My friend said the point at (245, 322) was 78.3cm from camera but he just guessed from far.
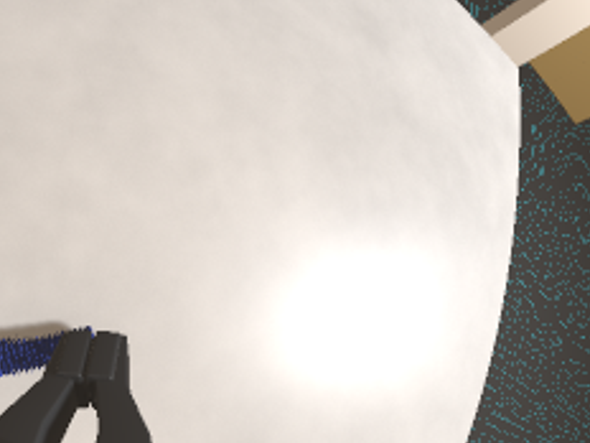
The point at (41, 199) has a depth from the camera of 16.6cm.
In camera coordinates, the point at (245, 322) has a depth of 20.8cm.
